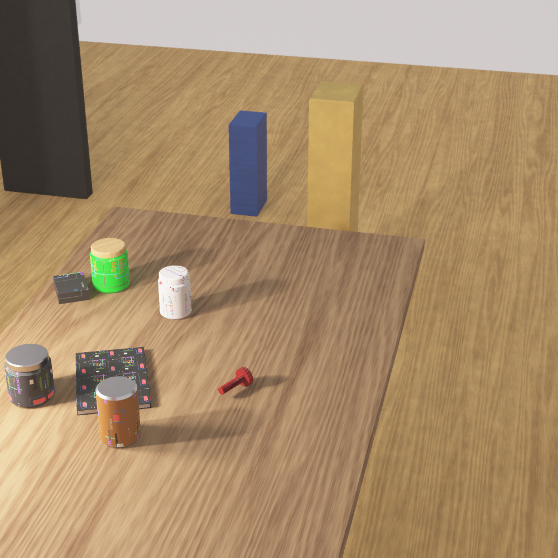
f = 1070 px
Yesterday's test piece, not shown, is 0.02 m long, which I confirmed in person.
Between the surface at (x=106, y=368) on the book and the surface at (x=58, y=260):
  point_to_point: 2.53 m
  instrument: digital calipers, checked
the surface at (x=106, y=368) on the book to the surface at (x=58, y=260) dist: 2.53 m
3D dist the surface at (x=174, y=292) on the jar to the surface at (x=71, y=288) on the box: 0.31 m
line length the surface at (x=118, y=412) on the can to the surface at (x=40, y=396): 0.26 m
